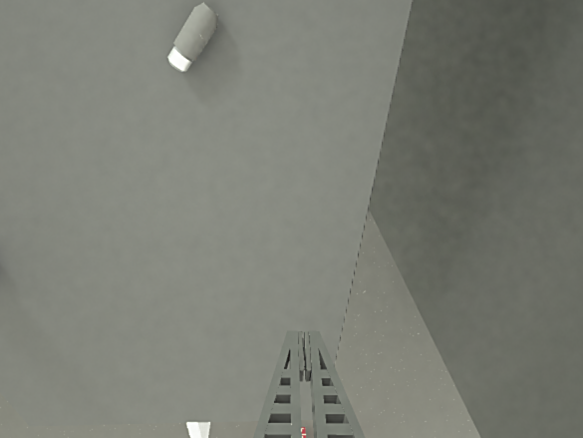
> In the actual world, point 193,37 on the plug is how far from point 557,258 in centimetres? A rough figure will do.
54 cm
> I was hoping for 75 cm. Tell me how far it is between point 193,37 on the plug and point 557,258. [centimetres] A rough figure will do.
54 cm
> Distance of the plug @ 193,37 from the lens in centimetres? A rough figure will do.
23 cm
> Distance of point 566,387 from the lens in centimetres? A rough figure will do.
44 cm
